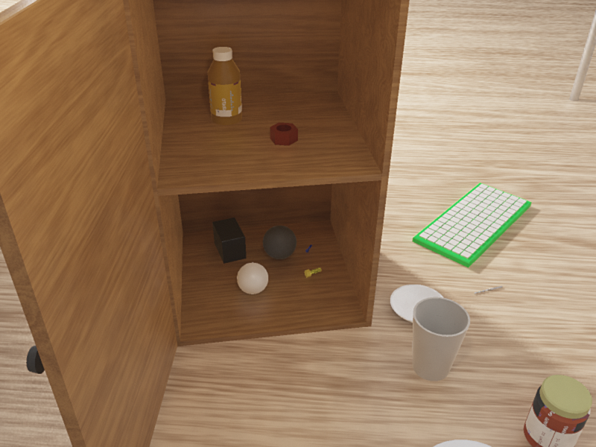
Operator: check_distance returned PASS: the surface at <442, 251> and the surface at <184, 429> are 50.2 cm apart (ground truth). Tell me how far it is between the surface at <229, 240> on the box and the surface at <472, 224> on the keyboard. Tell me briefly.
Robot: I get 43 cm.
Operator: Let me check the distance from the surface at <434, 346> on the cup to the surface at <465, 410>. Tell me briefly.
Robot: It comes to 9 cm.
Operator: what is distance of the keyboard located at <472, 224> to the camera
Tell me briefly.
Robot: The depth is 100.6 cm.
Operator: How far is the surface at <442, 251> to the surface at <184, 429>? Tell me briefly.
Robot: Using the given value, 50.2 cm.
